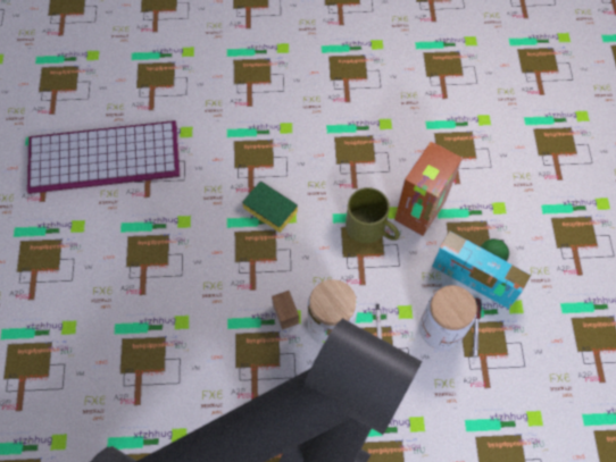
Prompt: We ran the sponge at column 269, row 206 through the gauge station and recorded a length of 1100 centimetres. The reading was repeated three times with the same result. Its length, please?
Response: That 1100 centimetres doesn't fit this picture. I'd estimate 9.6 centimetres.

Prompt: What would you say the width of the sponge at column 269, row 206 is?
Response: 6.6 centimetres.

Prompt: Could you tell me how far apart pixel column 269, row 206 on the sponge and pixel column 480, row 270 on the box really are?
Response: 41.4 centimetres.

